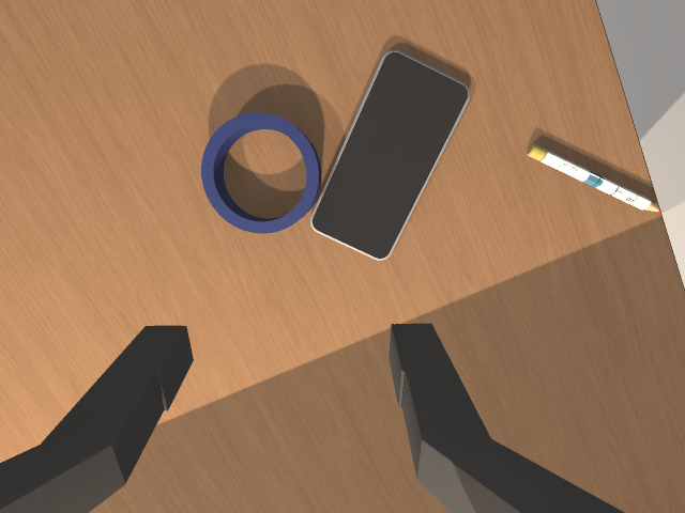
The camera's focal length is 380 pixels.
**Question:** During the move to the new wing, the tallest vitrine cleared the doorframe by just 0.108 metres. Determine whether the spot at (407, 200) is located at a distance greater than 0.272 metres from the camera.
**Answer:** yes

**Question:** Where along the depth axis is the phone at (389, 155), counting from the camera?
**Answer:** 0.318 metres

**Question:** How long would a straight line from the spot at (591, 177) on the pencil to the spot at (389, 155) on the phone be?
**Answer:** 0.166 metres

